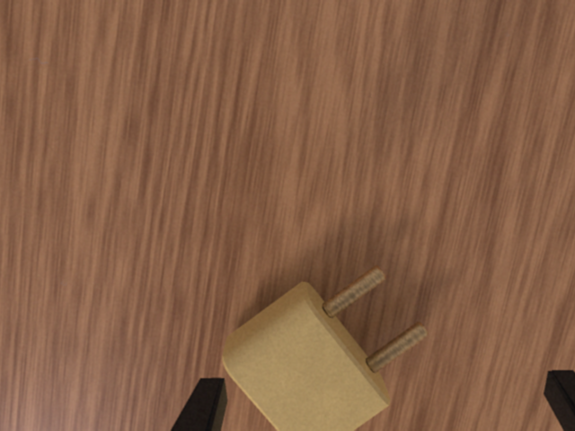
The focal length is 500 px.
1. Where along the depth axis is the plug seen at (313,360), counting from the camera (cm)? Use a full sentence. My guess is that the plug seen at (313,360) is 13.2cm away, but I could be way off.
The camera is separated from the plug seen at (313,360) by 11.9 cm.
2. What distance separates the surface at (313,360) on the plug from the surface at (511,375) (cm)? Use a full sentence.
Going straight from the surface at (313,360) on the plug to the surface at (511,375) covers 6.3 cm.
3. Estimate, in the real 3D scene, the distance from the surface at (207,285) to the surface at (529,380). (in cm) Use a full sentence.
A string stretched from the surface at (207,285) to the surface at (529,380) would measure 9.5 cm.
